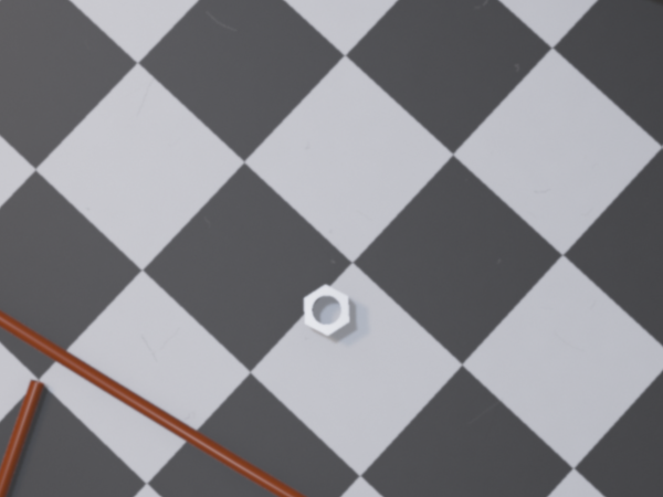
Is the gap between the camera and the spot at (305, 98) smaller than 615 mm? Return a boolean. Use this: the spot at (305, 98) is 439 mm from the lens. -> true
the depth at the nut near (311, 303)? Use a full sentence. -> The distance between the lens and the nut near (311, 303) is 427 mm.
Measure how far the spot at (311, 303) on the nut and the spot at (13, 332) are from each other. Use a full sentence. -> The vector from the spot at (311, 303) on the nut to the spot at (13, 332) has a length of 107 mm.
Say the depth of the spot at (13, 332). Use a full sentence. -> The distance between the lens and the spot at (13, 332) is 432 mm.
